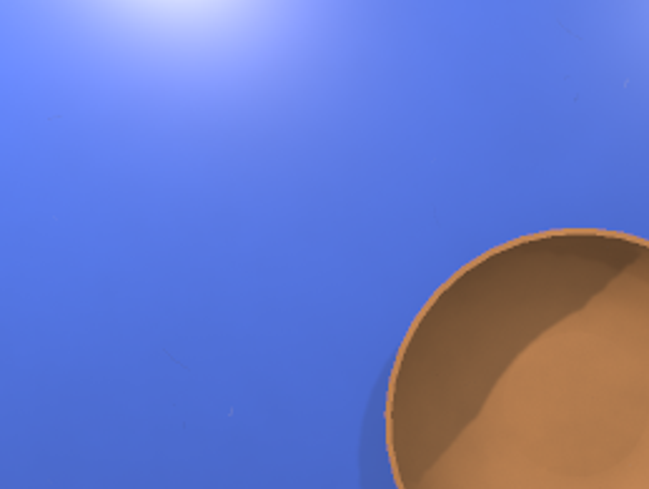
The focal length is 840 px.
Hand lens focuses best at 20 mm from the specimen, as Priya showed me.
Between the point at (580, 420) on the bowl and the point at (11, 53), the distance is 358 mm.
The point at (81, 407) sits 490 mm from the camera.
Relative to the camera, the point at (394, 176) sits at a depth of 443 mm.
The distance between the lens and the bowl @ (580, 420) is 416 mm.
